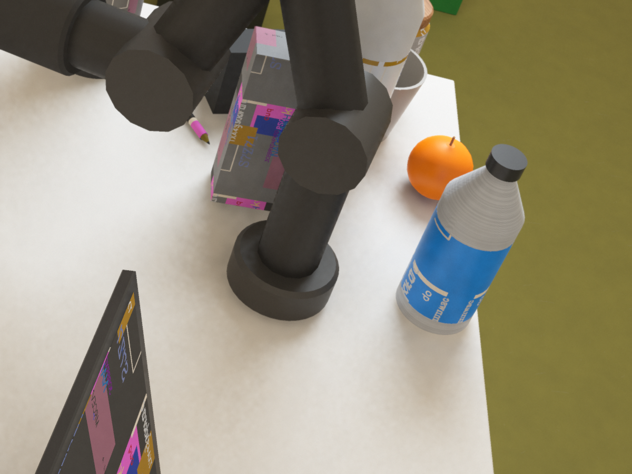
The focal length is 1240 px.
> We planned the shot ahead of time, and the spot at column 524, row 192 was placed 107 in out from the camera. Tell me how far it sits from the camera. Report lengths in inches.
According to the information above, 107 in.
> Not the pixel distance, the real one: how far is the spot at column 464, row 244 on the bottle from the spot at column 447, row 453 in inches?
7 in
